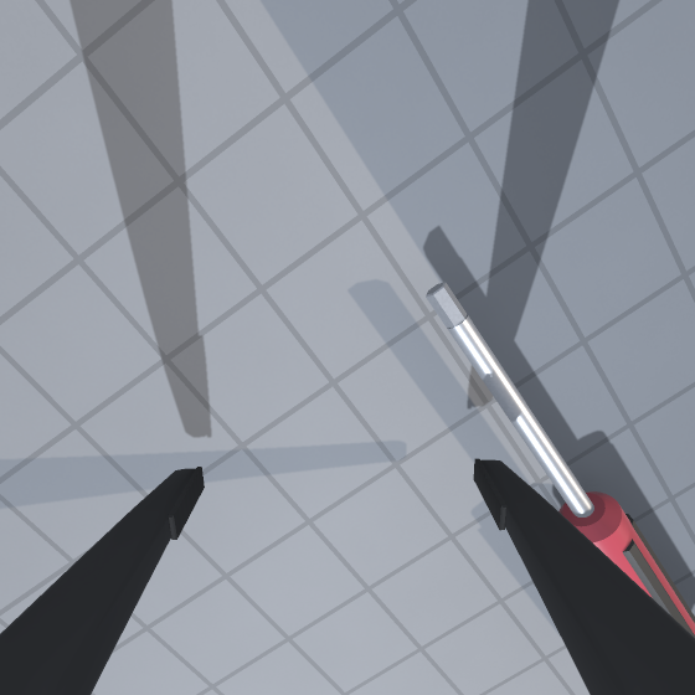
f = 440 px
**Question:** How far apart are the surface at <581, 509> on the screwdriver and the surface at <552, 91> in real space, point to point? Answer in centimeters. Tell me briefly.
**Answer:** Somewhere around 10.8 cm.

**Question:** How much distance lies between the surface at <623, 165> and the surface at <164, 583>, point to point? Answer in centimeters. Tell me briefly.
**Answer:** Close to 17.3 cm.

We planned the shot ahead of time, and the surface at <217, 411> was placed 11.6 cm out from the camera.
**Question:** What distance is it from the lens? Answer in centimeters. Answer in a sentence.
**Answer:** The depth is 11.6 cm.

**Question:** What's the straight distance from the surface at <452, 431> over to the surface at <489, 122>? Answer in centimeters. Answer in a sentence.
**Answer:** It comes to 7.9 cm.

